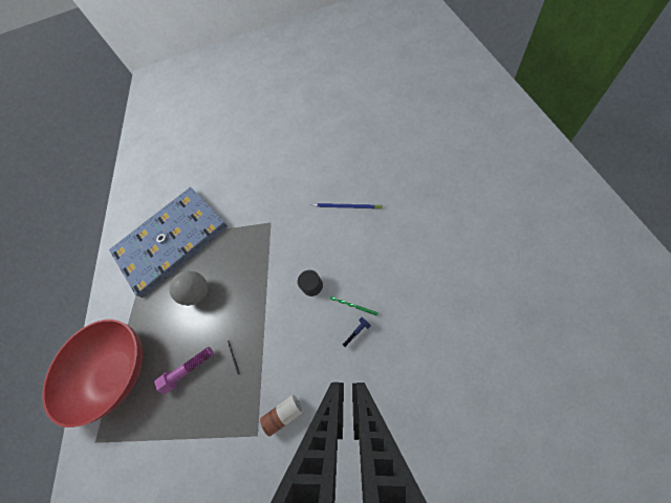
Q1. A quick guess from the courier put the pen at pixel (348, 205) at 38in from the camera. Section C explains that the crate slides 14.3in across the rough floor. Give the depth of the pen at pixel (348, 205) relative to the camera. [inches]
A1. 20.5

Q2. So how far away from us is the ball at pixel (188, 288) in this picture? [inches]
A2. 17.7

